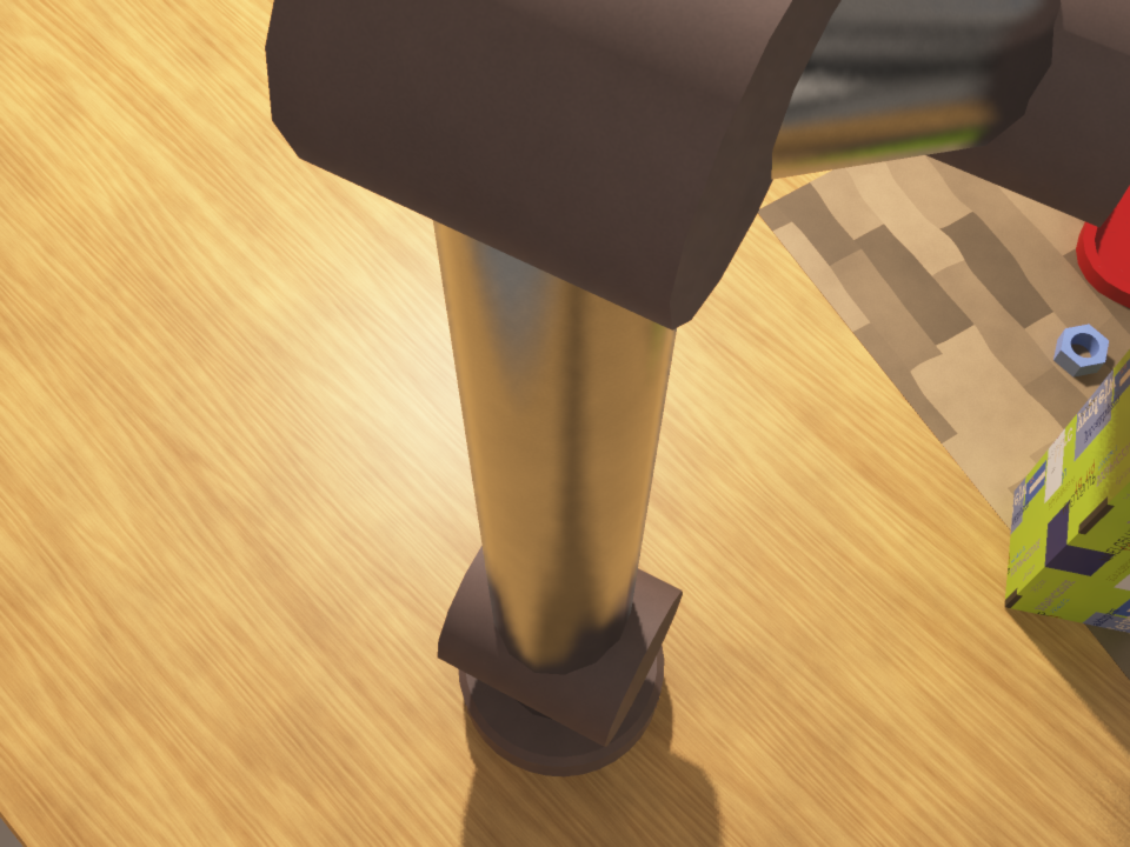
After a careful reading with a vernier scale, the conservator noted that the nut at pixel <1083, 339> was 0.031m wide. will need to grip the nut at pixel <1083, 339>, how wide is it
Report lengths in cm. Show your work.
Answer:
Actual span = 3.1 cm (given)
So the width is 3.1 cm.
